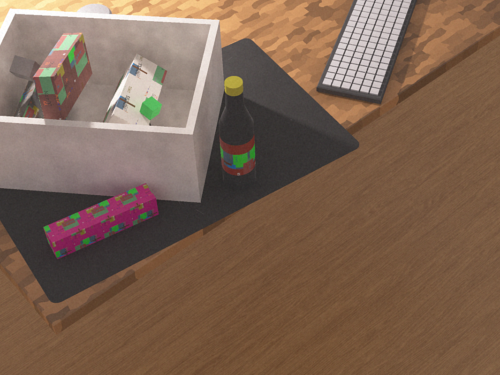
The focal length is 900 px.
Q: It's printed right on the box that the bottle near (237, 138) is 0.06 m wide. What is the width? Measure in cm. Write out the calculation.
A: Actual size ≈ 6.0 cm (as stated)
There's nothing to calculate: the width is 6.0 cm.
